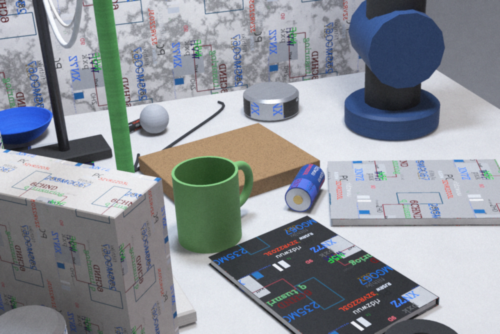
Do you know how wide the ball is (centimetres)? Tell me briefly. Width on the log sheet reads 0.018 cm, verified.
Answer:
I think there's been a mix-up: it looks like 4.2 cm, not 0.018 cm.
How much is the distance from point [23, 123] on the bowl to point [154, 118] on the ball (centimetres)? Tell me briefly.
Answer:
That's roughly 21.4 cm.
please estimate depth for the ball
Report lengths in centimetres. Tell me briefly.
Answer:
It's about 106.3 cm away.
